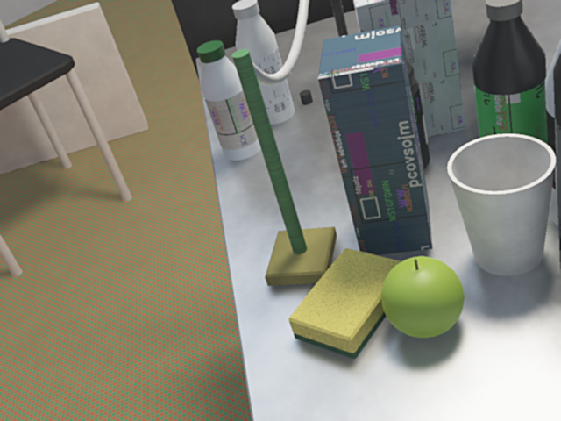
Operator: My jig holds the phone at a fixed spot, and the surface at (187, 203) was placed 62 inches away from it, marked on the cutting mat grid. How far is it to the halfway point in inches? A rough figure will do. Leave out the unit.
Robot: 31
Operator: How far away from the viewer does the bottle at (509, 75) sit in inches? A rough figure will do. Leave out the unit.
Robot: 19
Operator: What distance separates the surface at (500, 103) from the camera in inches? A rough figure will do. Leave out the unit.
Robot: 19
